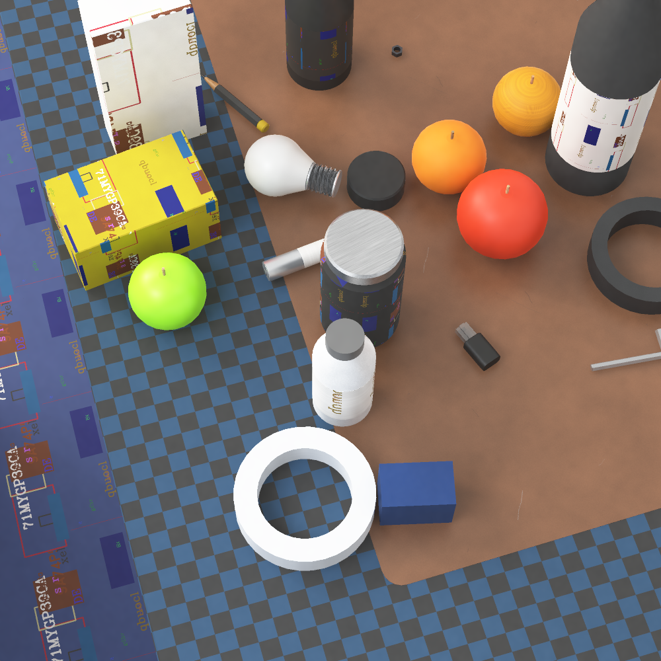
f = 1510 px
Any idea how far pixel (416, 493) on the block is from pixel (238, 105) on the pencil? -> Around 0.42 m, point to point.
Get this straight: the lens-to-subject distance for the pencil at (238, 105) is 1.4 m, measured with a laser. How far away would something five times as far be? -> Going by the figure you gave, it's 7 m.
